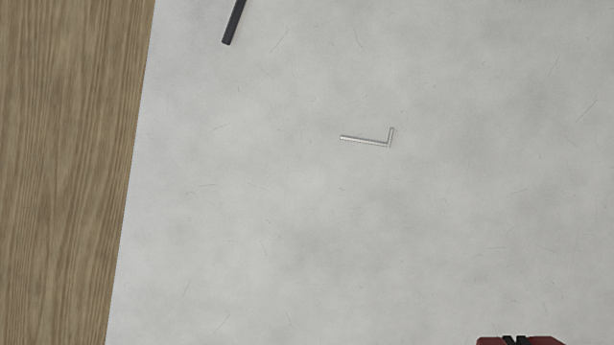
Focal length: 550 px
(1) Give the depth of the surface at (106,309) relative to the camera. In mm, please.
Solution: about 1190 millimeters
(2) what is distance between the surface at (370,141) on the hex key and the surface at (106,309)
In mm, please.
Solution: about 975 millimeters
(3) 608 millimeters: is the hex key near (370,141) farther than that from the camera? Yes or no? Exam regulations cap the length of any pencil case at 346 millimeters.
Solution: no
